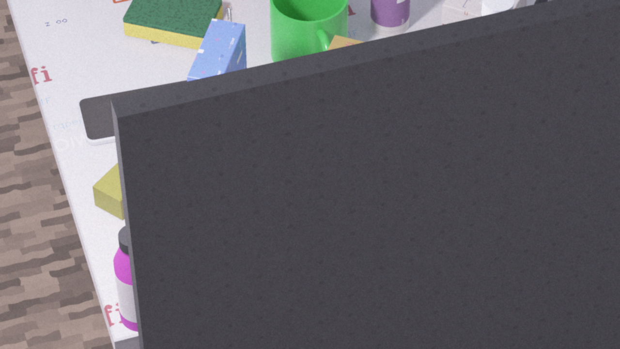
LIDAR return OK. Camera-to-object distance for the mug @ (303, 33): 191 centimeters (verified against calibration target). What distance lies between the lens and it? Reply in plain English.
191 centimeters from the camera.
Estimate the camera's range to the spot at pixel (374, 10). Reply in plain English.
The camera is 199 centimeters from the spot at pixel (374, 10).
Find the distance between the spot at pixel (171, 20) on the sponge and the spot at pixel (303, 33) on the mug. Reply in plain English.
17 centimeters
